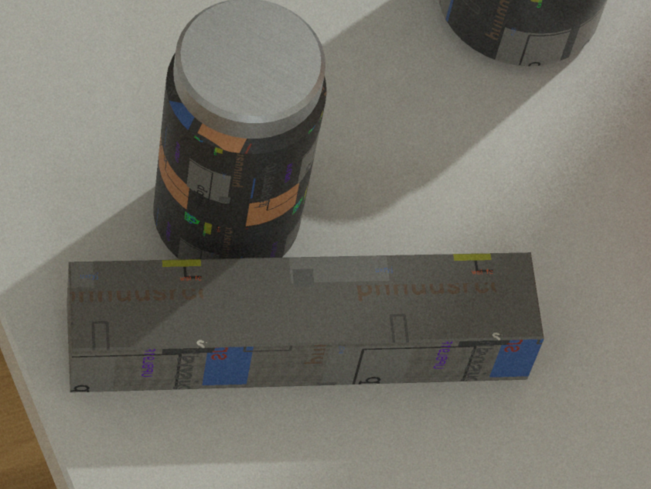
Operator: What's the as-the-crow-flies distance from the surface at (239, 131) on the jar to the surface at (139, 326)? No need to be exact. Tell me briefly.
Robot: About 4 inches, straight-line.
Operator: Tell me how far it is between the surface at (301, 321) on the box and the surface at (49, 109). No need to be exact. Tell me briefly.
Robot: 7 inches
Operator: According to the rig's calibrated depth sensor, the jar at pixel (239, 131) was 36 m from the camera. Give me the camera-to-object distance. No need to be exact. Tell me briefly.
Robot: It looks closer to 36 inches, so I'd double-check that 36 m.
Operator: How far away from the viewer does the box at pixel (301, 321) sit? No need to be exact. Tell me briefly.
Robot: 37 inches.
